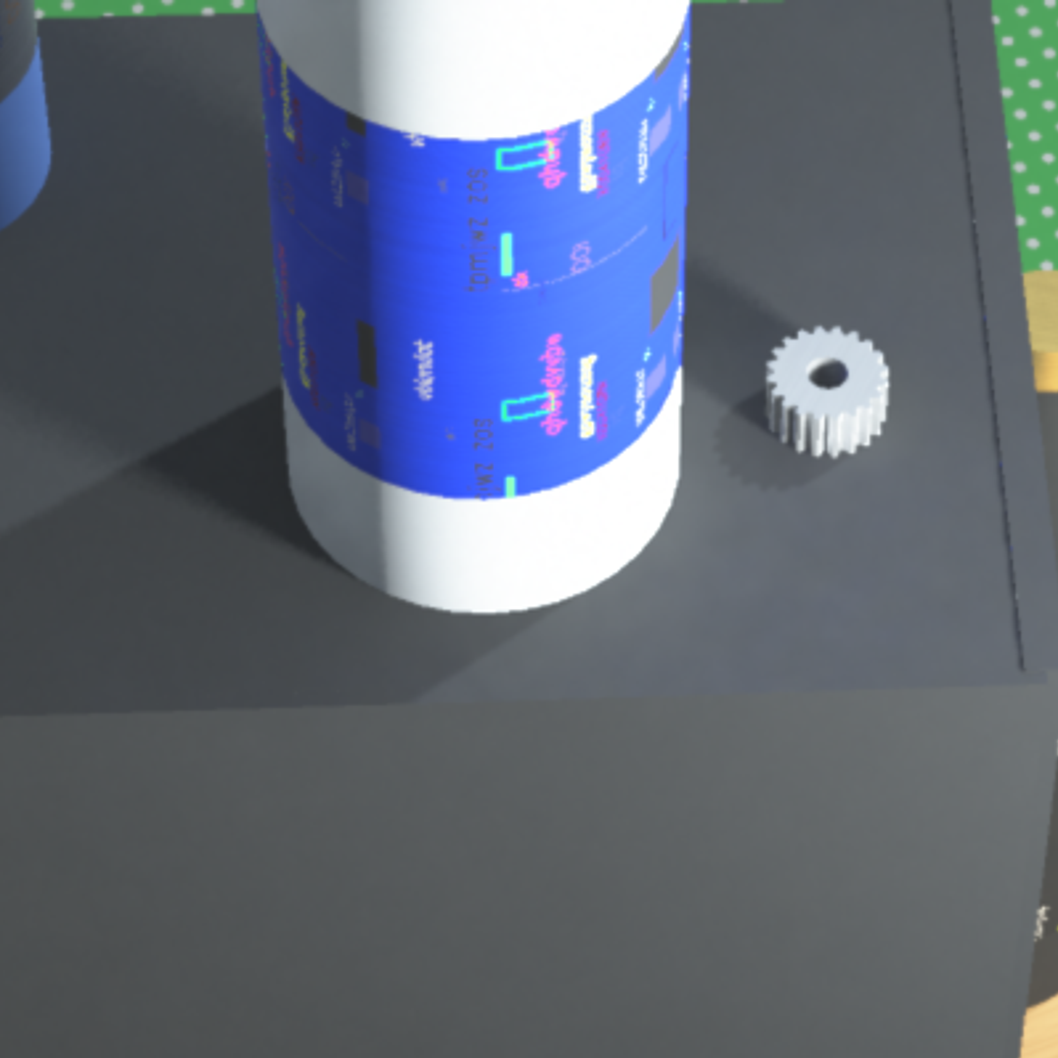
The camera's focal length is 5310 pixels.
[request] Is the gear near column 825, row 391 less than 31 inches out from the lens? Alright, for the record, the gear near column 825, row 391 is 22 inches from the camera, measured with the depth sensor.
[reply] Yes
